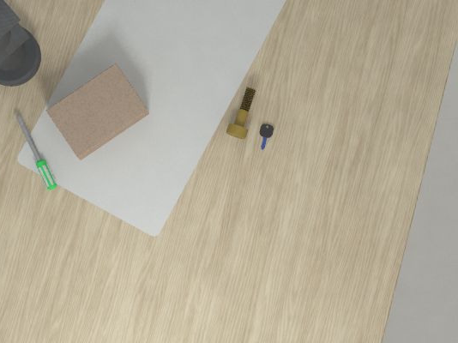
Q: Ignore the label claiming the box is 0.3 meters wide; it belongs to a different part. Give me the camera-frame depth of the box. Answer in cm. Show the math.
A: Real size ~ 12.2 cm
Edge pixels: (62, 135), (132, 88)
Size in pixels = sqrt((132 - 62)**2 + (135 - 88)**2) = 84 px
Focal length ~ 1160 px
Distance from the camera = focal length * real size / size in pixels = 1160 * 12.2 / 84 = 168.5 cm
